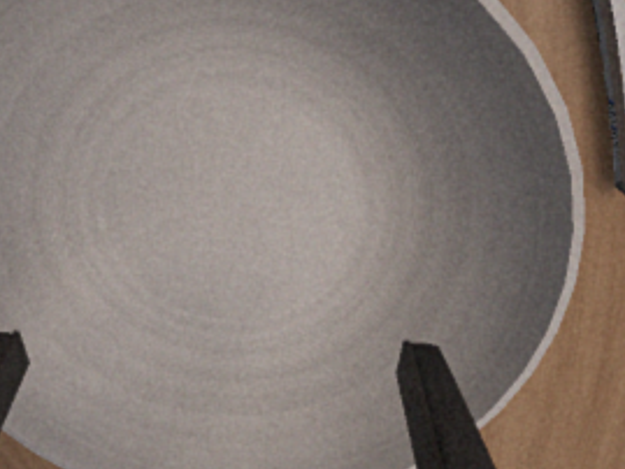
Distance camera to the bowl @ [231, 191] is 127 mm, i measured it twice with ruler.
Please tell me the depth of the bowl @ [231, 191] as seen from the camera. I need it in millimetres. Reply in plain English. The distance from the camera to the bowl @ [231, 191] is 127 mm.
